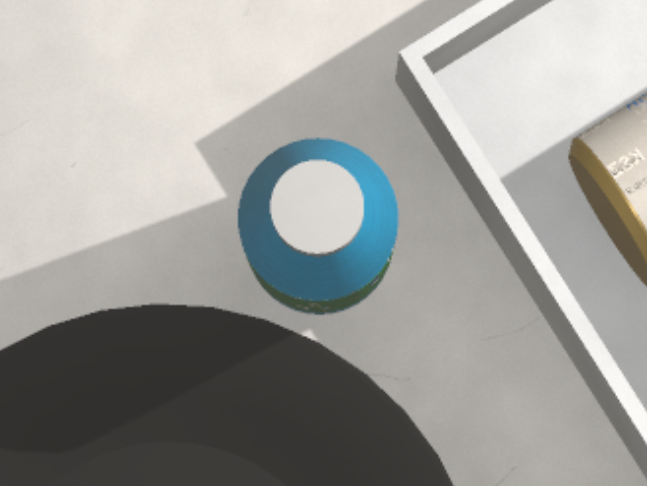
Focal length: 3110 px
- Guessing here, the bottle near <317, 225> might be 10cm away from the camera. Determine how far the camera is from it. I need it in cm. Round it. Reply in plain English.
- 99cm from the camera.
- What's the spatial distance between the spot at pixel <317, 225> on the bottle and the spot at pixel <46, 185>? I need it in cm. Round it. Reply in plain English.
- They're about 17cm apart.
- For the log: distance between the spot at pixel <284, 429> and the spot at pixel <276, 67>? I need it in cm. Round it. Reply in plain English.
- 13cm
